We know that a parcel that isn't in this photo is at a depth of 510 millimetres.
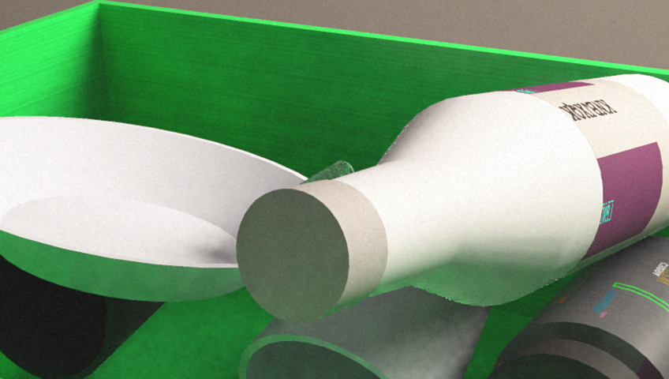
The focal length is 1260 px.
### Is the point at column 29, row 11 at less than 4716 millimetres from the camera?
Yes.

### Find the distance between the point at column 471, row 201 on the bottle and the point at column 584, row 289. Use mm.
Approx. 127 millimetres.

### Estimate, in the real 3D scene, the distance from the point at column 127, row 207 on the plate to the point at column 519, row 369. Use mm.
Approx. 166 millimetres.

